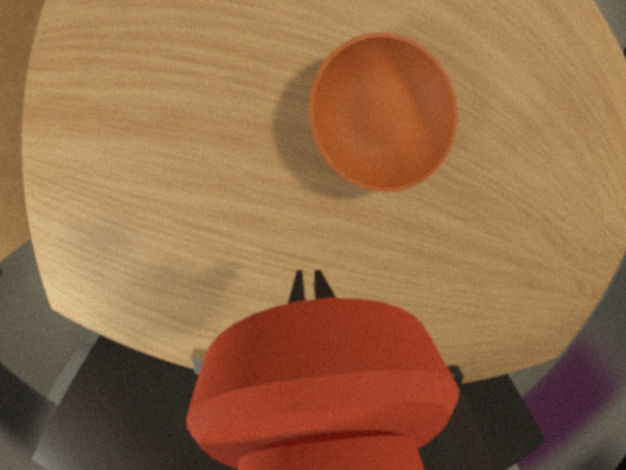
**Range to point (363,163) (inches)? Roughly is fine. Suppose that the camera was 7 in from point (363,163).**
7 in.

